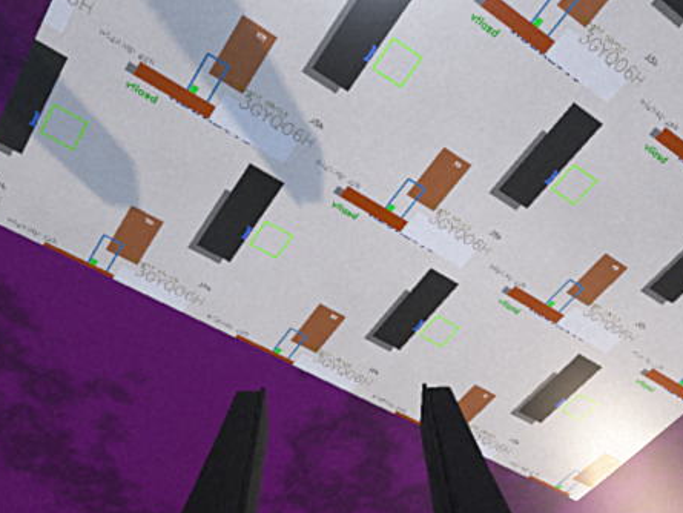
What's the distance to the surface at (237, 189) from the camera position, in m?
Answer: 0.146
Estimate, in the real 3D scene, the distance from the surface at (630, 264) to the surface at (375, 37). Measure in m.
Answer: 0.093
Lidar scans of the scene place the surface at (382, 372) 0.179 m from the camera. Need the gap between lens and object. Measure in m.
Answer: 0.179
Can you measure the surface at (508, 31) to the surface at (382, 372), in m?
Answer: 0.102
